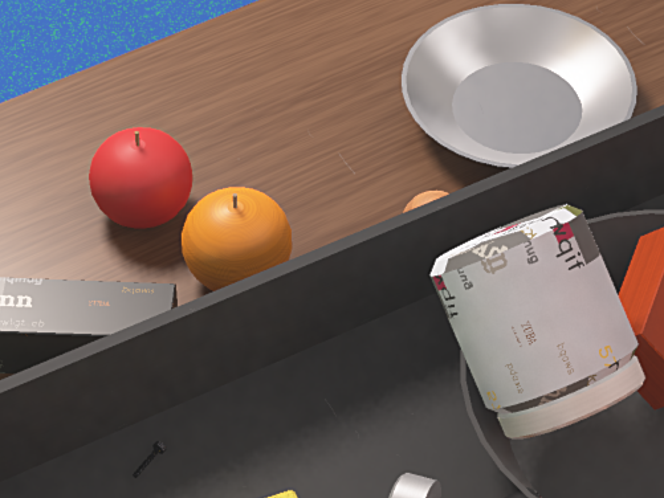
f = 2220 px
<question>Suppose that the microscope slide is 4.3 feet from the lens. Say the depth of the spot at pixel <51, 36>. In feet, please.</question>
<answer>Roughly 7.6 feet.</answer>
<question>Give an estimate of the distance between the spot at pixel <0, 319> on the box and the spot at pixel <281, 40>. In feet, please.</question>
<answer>Roughly 1 foot.</answer>
